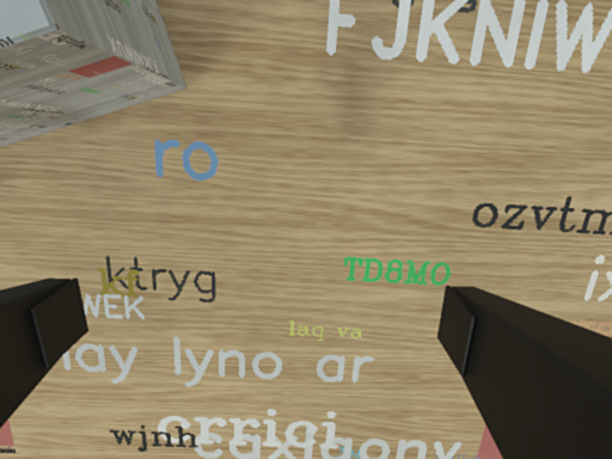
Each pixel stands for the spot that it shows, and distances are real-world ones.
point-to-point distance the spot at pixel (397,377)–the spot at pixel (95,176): 19.7 cm
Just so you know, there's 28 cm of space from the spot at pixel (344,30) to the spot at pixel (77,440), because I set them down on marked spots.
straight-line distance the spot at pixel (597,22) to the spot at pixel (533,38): 2.8 cm
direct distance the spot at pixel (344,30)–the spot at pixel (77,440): 28 cm
